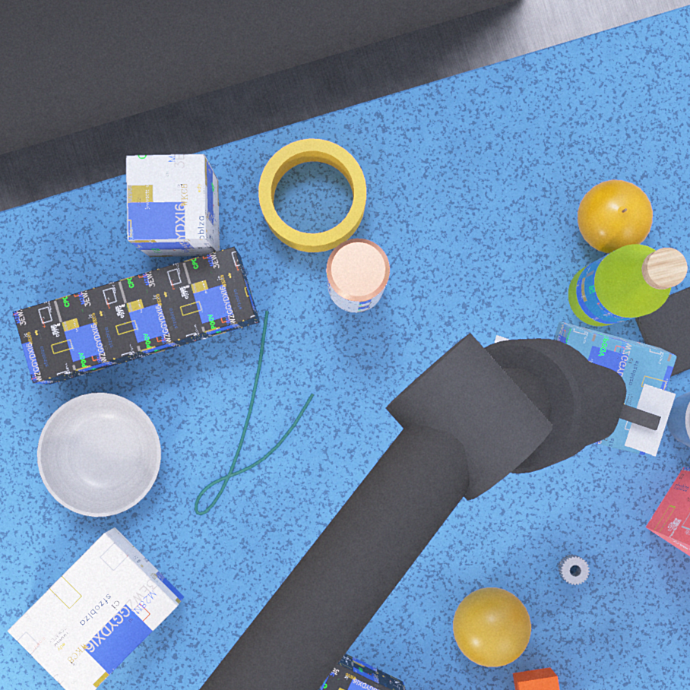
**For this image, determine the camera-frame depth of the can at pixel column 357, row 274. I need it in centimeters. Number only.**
98.5

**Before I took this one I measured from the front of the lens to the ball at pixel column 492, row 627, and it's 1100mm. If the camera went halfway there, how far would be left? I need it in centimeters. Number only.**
55

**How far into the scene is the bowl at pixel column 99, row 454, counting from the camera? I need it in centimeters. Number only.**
117.4

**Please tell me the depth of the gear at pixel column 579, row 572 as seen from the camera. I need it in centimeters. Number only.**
116.3

